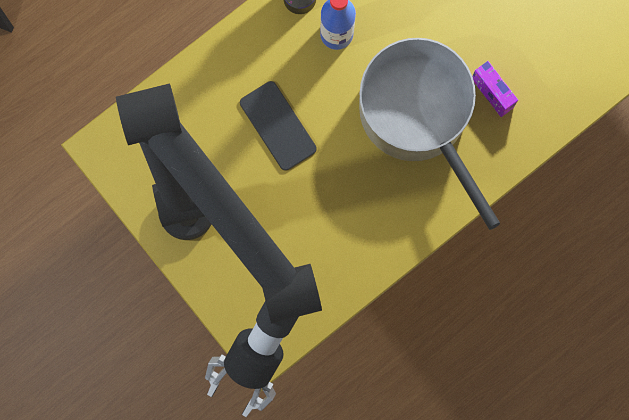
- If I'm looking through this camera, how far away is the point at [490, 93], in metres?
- Roughly 3 m
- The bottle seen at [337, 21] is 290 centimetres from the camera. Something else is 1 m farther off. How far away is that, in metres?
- 3.9 m
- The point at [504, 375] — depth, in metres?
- Roughly 3.88 m
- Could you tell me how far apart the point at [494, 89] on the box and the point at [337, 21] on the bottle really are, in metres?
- Roughly 0.31 m
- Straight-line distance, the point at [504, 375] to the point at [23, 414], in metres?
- Roughly 1.1 m
